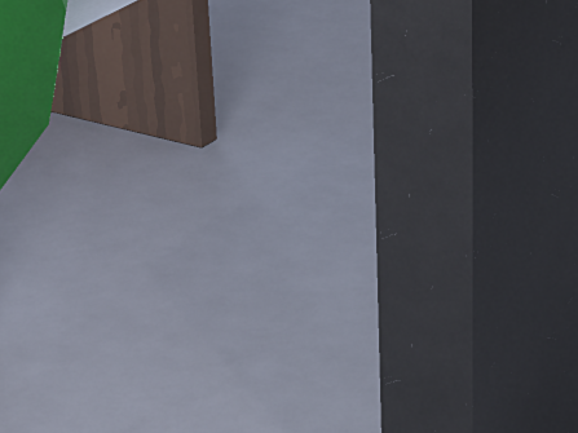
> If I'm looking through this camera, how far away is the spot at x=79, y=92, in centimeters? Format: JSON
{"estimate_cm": 333}
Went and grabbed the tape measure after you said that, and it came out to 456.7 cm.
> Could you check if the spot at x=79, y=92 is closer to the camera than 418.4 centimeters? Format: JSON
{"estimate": false}
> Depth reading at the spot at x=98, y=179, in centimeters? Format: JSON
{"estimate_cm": 428.5}
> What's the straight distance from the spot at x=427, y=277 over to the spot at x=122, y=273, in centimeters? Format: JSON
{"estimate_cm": 123.4}
